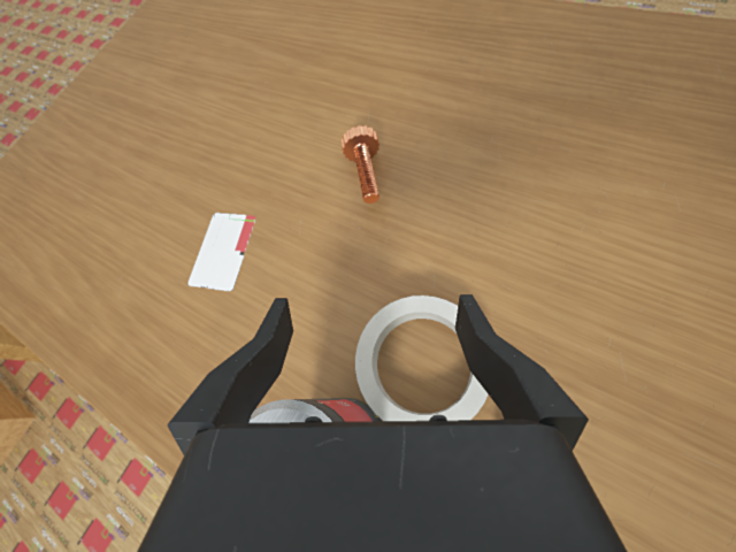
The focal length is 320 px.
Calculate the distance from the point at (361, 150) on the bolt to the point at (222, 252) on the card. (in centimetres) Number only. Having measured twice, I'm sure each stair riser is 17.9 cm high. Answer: 18.1
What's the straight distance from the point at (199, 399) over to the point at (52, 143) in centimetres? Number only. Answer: 59.8
